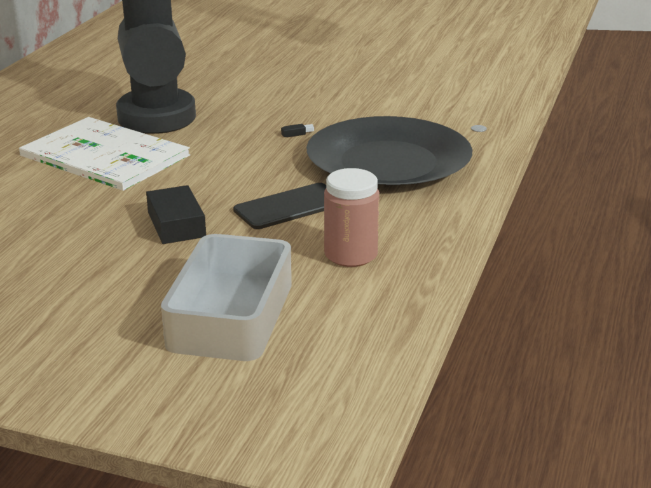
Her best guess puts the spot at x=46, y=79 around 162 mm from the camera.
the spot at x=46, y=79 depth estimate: 1989 mm
